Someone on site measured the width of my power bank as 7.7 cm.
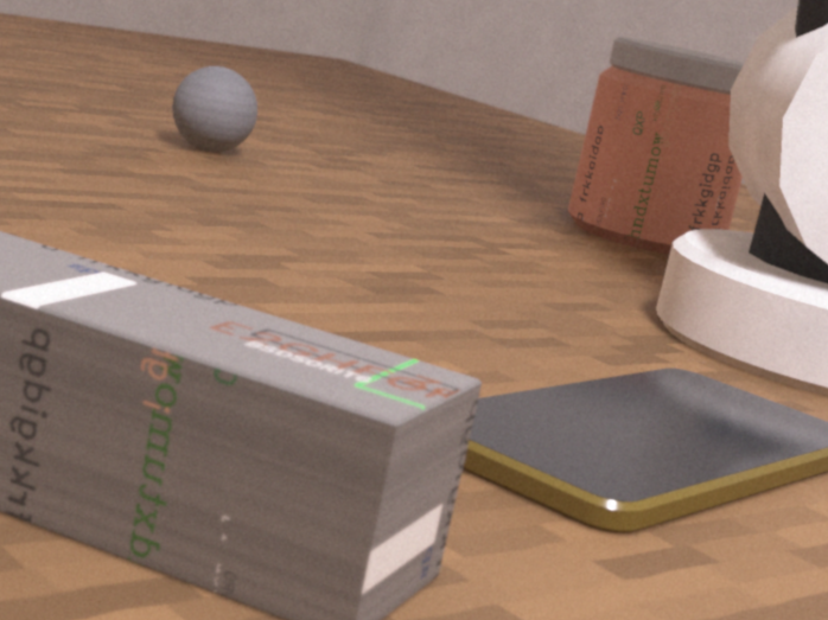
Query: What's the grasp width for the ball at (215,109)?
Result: About 4.2 cm.
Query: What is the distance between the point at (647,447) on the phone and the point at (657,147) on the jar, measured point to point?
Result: Close to 37.7 cm.
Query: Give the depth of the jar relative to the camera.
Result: About 77.5 cm from the camera.
